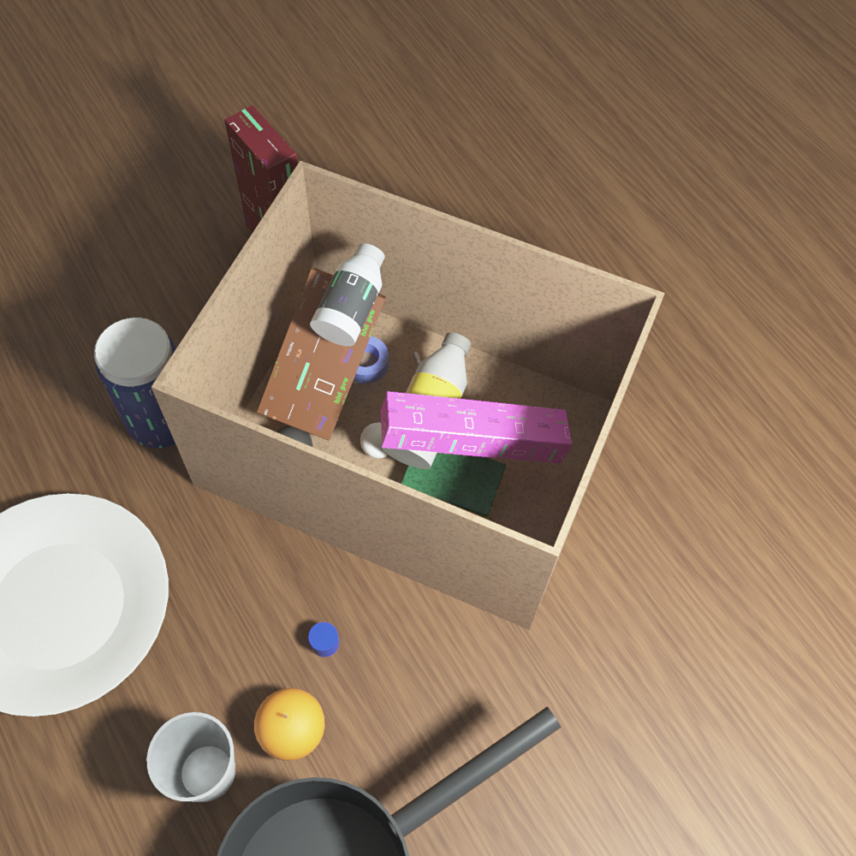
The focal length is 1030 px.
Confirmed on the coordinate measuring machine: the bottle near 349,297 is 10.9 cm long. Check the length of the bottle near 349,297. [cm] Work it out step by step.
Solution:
Actual size = 10.9 cm (your figure)
So the length is 10.9 cm.
